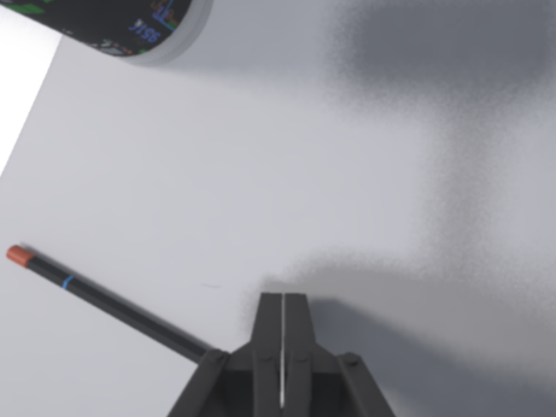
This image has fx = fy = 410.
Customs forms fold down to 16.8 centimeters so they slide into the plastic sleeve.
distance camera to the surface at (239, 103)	16.9 centimeters
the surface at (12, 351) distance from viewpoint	20.9 centimeters
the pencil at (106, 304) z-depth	18.3 centimeters
